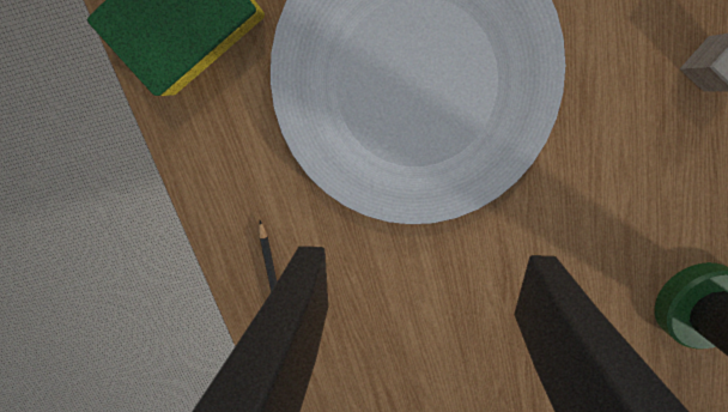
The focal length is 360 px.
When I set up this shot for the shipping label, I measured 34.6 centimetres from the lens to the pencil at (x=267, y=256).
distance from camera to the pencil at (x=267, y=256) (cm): 34.6
